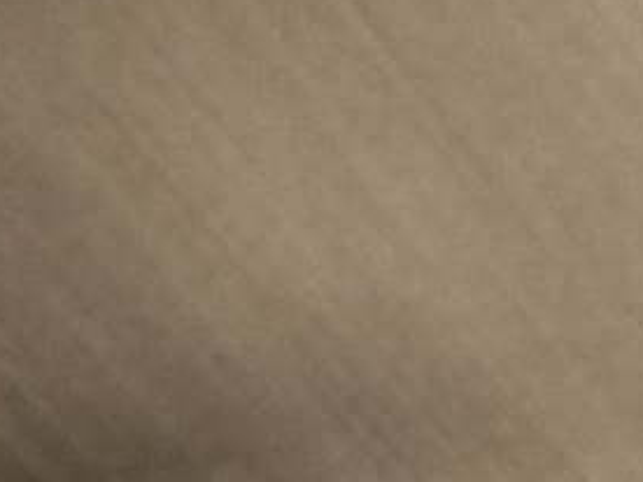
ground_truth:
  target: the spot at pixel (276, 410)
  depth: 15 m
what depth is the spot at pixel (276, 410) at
15 m can't be right. It looks like about 15.1 cm.
